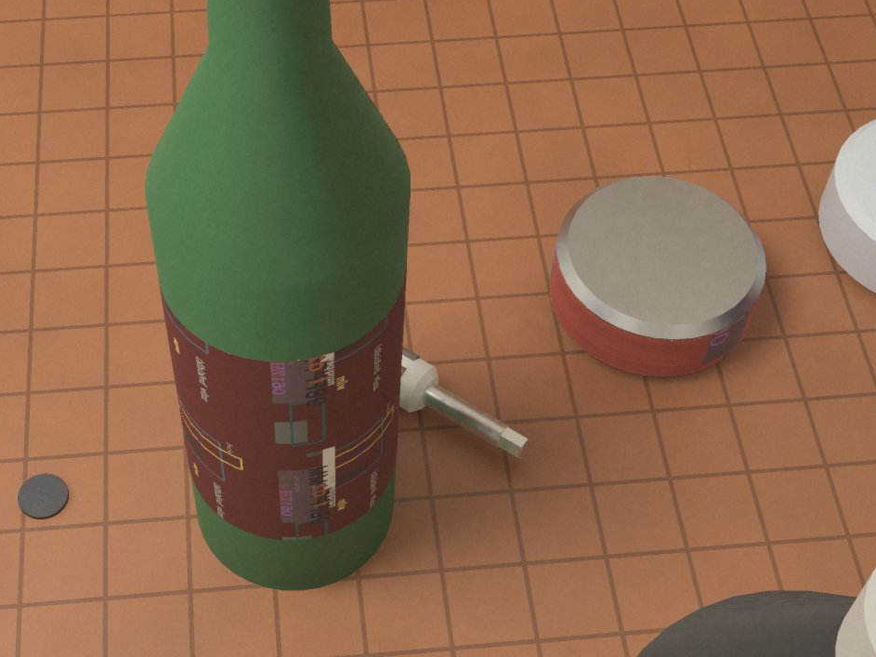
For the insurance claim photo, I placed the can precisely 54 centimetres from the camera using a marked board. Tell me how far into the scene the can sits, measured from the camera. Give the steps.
Depth ≈ 54.0 cm (as stated)
There's nothing to calculate: the depth is 54.0 cm.
